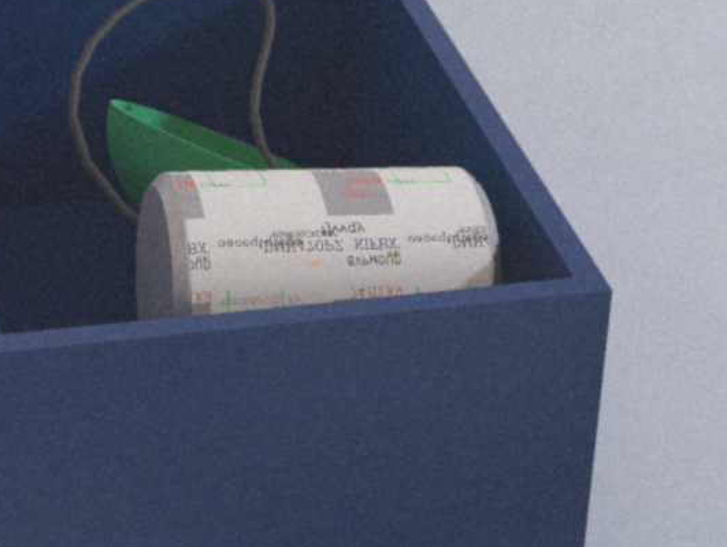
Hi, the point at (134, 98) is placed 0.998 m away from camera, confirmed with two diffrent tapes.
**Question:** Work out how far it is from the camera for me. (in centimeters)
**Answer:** 99.8 centimetres

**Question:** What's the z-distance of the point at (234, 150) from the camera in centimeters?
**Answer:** 95.9 centimetres

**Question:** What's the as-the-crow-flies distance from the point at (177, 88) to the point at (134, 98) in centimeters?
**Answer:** 1.8 centimetres

